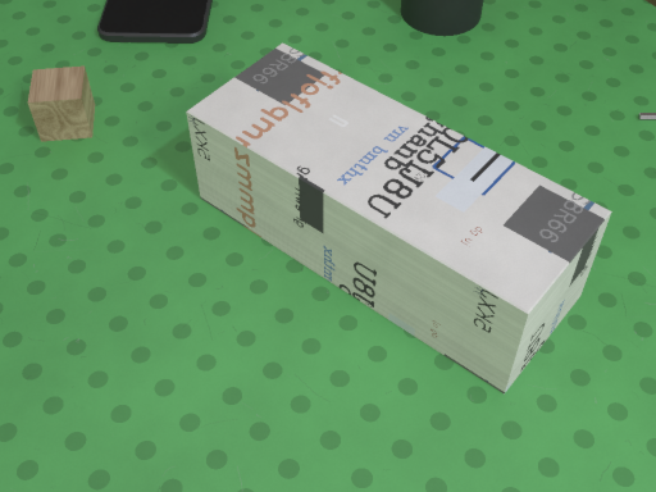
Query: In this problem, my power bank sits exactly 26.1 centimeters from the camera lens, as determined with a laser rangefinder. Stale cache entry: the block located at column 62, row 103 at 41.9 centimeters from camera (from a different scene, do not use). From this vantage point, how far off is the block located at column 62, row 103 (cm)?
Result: 52.2
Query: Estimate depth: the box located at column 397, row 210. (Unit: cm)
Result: 41
